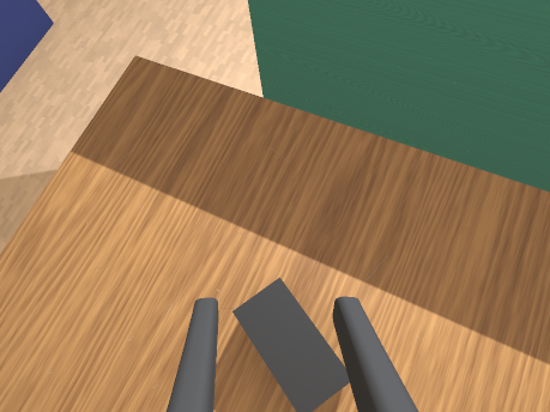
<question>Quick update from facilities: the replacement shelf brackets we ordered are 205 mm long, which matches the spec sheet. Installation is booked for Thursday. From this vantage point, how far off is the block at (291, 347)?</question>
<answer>That's 286 mm.</answer>
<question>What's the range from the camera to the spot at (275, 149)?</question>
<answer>It's 402 mm away.</answer>
